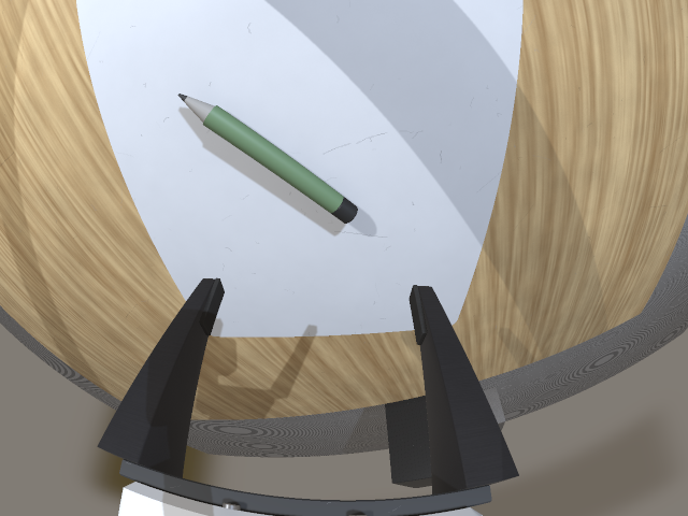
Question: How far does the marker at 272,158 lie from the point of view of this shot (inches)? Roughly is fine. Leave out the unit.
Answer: 7

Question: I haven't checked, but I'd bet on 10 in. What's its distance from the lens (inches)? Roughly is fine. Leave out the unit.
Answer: 7

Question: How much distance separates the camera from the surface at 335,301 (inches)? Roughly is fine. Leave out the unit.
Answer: 11

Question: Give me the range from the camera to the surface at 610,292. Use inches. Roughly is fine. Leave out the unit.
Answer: 12

